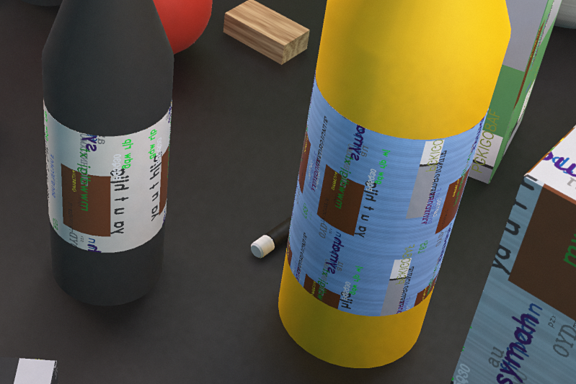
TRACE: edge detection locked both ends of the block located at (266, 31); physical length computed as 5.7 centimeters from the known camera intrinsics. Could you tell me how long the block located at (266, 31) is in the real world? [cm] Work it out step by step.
Physical size: about 5.7 cm (as stated)
No estimate is needed, so the answer is 5.7 cm.
